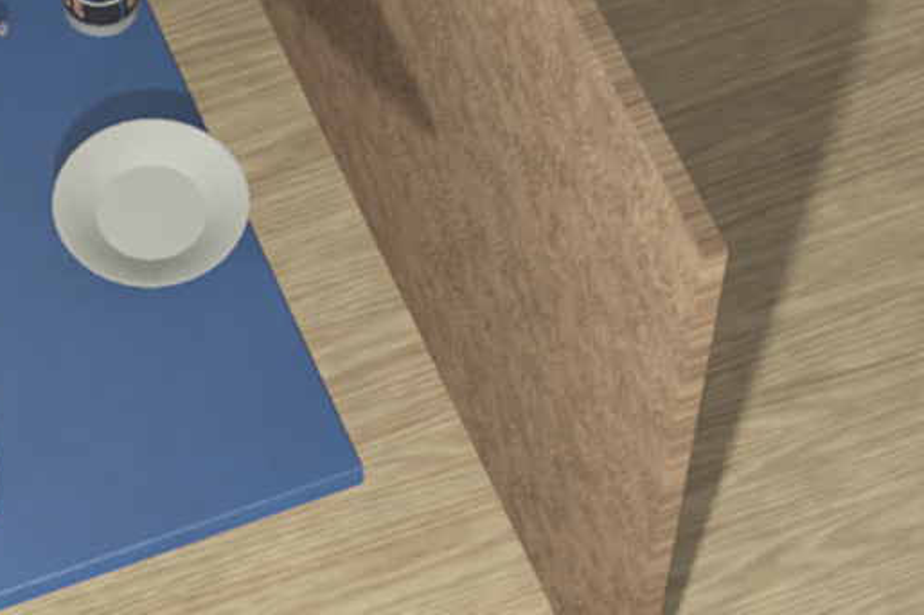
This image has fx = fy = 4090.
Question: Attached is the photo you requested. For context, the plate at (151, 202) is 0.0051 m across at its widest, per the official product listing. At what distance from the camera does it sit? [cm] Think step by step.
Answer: 0.0051 m can't be right, so I'll go by the picture.
True span ~ 16.0 cm
Endpoints: (54, 202), (248, 202)
Span in pixels = 248 - 54 = 194 px
Depth = focal length * true span / span in pixels = 4090 * 16.0 / 194 = 337.3 cm
